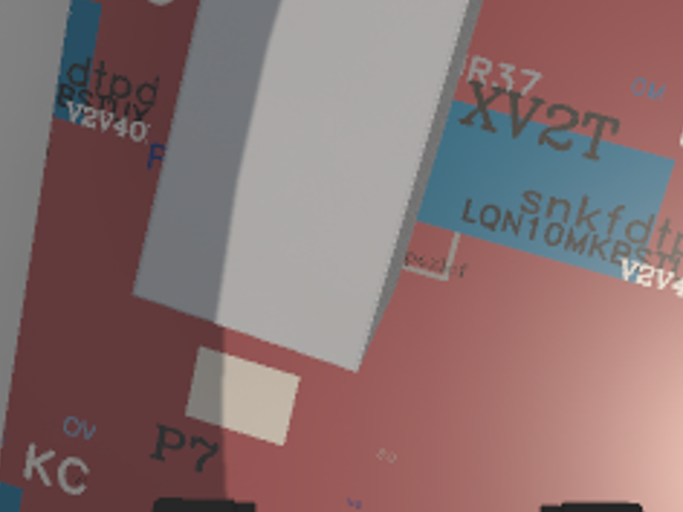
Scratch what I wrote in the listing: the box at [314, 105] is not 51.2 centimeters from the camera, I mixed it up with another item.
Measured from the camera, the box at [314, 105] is 24.4 centimeters away.
